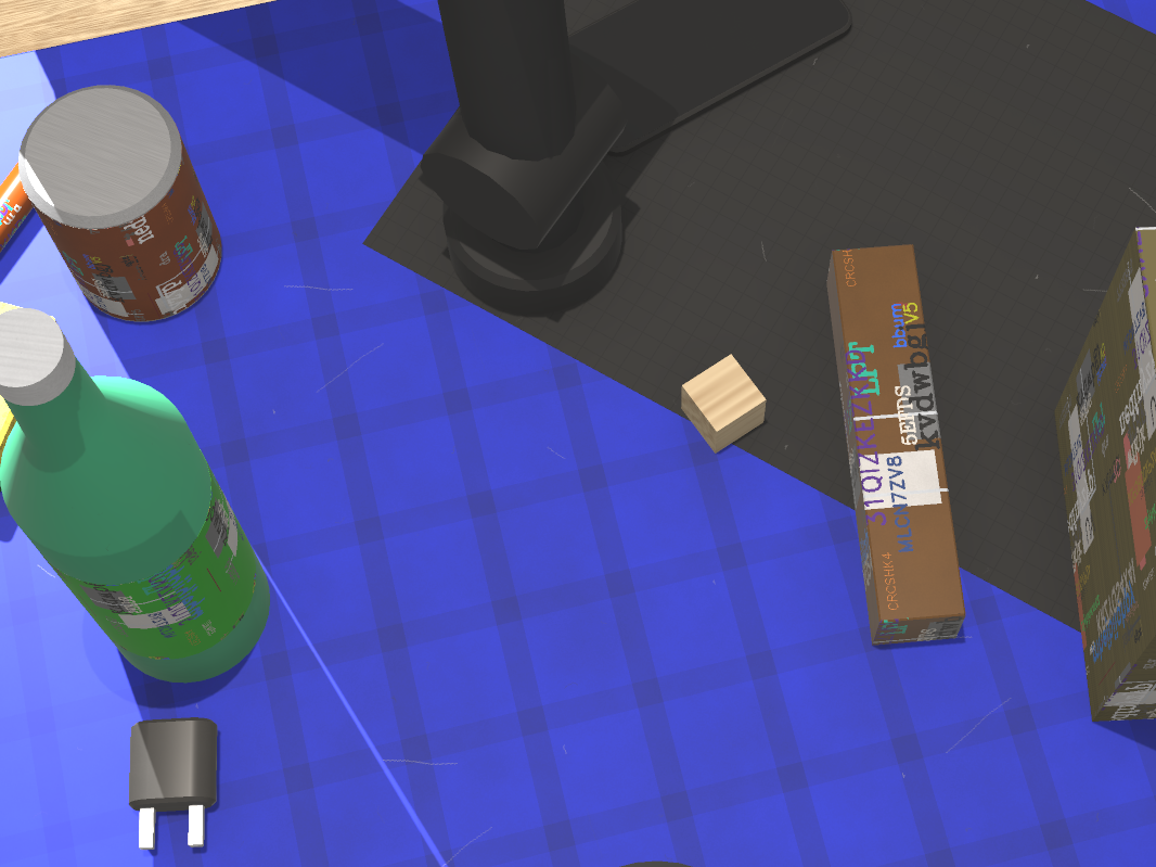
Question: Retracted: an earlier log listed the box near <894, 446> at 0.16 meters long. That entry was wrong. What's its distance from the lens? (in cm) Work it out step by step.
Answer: True size: about 19.3 cm
Edges: (870, 247), (920, 640)
Size in the image = sqrt((920 - 870)^2 + (640 - 247)^2) = 396 px
Focal length: about 2230 px
Distance from the camera = focal length * true size / size in the image = 2230 * 19.3 / 396 = 108.7 cm
